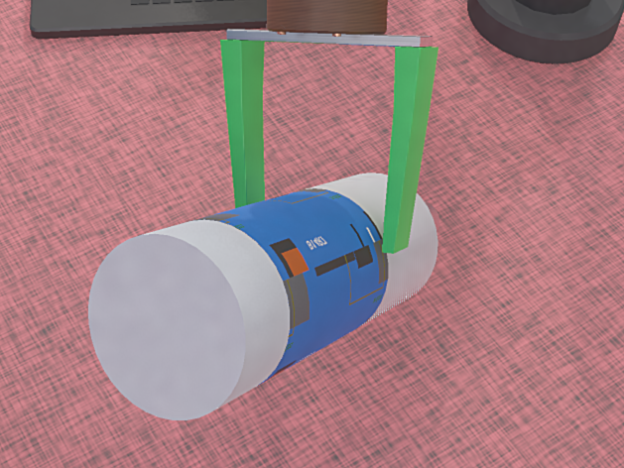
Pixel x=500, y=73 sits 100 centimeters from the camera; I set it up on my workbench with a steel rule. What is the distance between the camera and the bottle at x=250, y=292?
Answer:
51.4 centimeters
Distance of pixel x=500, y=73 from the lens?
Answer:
100 centimeters
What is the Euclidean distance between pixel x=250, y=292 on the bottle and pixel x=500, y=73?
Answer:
56 centimeters
